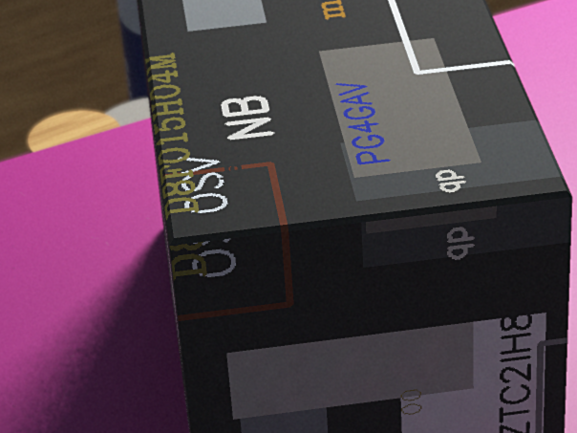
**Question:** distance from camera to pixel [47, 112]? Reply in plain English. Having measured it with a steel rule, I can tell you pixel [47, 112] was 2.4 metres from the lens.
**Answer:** The camera is 2.4 metres from pixel [47, 112].

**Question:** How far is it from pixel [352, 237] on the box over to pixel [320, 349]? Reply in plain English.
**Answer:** 0.02 metres

